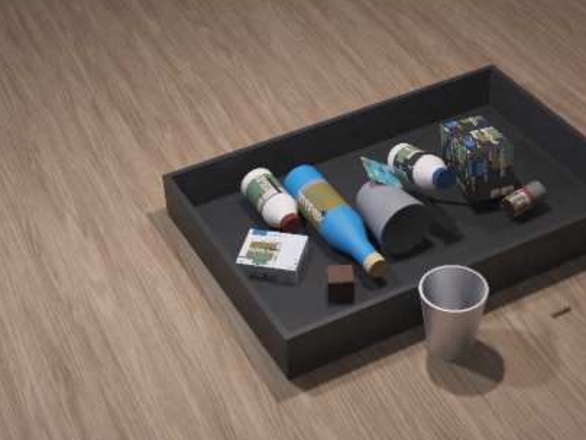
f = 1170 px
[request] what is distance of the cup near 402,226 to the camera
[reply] about 1.73 meters
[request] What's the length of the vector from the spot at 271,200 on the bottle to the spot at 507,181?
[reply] about 0.35 meters
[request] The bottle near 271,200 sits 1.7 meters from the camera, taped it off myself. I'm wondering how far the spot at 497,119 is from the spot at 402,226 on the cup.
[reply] about 0.33 meters
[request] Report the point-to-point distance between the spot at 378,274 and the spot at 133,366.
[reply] about 0.35 meters
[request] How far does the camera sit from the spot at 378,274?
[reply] about 1.61 meters
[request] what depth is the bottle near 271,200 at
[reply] 1.7 meters
